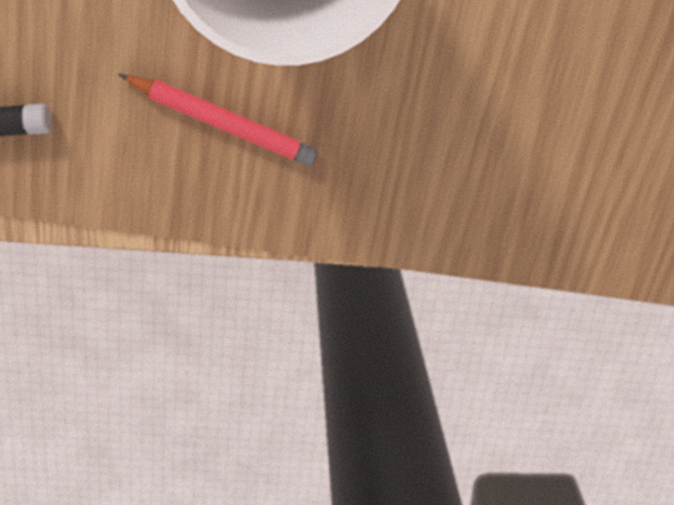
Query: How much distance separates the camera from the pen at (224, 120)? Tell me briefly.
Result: Roughly 38 cm from the viewpoint.
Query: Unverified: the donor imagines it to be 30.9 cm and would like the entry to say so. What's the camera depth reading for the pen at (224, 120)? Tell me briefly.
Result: Roughly 38 cm.
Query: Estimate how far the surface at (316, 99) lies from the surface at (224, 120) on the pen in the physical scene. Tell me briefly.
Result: Looks like 4.2 cm.
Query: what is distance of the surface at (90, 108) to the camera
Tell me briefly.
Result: About 38.3 cm from the camera.
